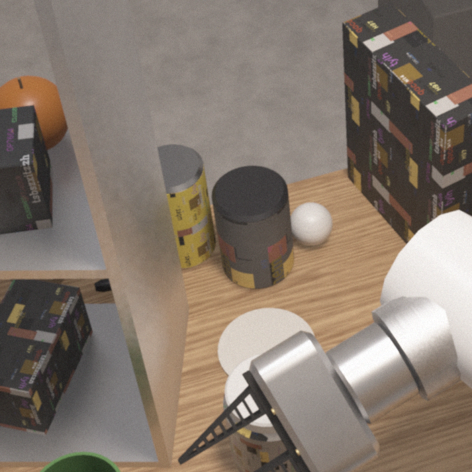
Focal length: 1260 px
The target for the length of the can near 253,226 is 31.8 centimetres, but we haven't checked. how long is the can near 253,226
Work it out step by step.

Distance ≈ 124.7 cm
Edge pixels: (245, 166), (263, 288)
Size in the image = √((263 − 245)² + (288 − 166)²) = 123 px
Real size = distance × size in the image ÷ focal length = 124.7 × 123 ÷ 1260 = 12.2 cm
